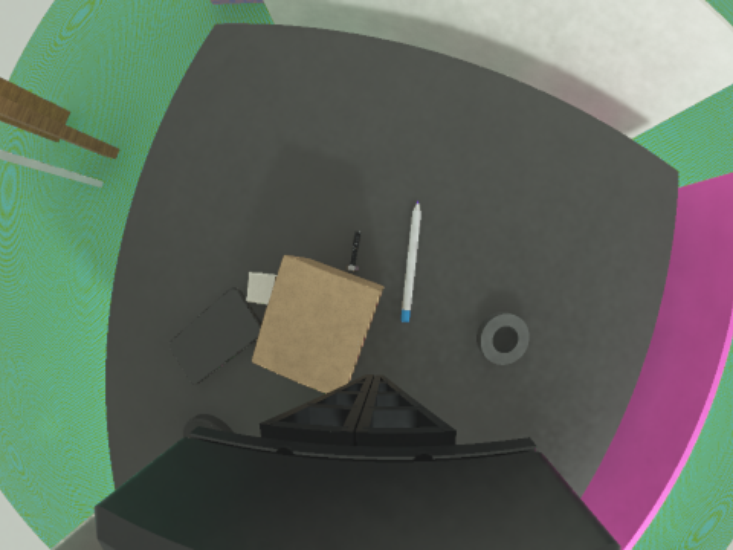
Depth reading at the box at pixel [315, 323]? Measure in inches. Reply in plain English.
Measured from the camera, the box at pixel [315, 323] is 11 in away.
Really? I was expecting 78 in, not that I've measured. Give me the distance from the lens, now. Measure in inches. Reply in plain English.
Along the camera's viewing axis, the box at pixel [315, 323] is 11 in out.
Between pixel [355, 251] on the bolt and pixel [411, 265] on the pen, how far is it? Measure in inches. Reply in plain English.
From pixel [411, 265] on the pen to pixel [355, 251] on the bolt it is 2.5 in.
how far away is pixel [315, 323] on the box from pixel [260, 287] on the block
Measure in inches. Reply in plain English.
A string stretched from pixel [260, 287] on the block to pixel [315, 323] on the box would measure 4 in.
